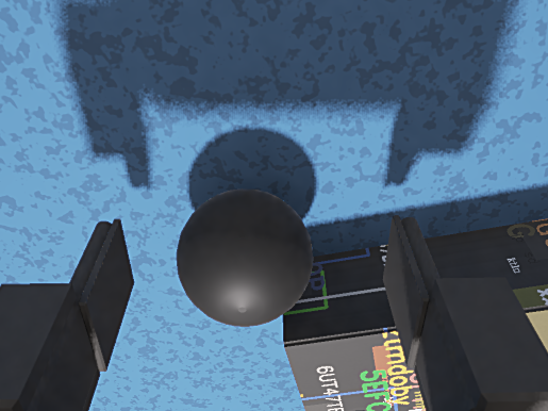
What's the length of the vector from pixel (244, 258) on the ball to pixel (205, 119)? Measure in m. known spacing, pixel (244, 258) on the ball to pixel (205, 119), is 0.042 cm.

0.042 cm can't be right. It looks like about 0.042m.

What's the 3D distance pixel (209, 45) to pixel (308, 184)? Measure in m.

approximately 0.052m

